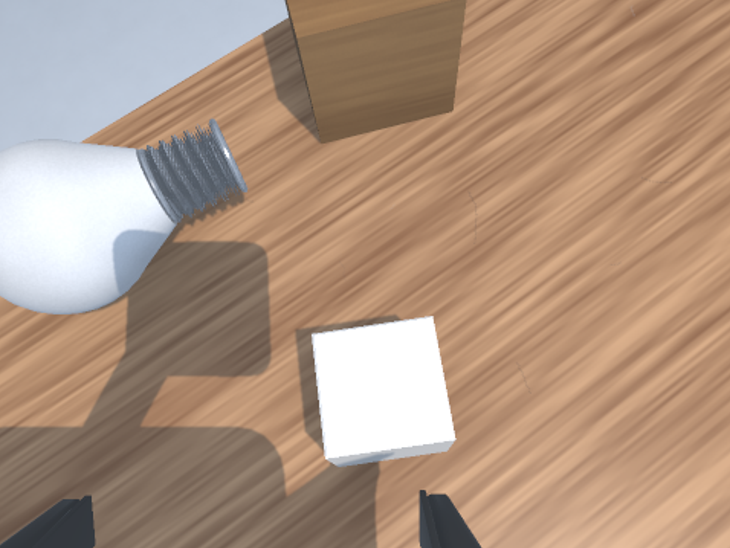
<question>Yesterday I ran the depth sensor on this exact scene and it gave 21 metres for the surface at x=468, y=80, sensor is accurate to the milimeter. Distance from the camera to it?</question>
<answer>21 metres can't be right. It looks like about 0.226 metres.</answer>
